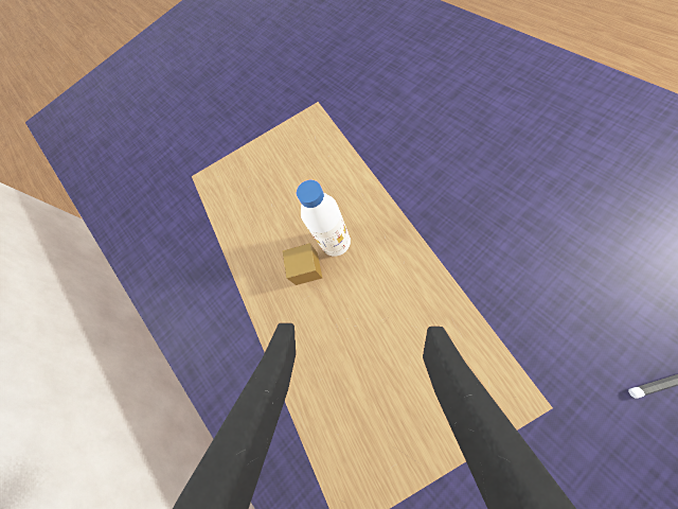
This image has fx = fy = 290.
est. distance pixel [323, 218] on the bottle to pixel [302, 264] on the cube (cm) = 9.6
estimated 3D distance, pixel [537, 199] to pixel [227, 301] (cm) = 51.3
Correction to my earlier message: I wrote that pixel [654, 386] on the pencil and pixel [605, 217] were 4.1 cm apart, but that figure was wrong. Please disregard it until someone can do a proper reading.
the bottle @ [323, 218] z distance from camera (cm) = 36
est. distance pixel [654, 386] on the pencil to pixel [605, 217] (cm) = 21.9
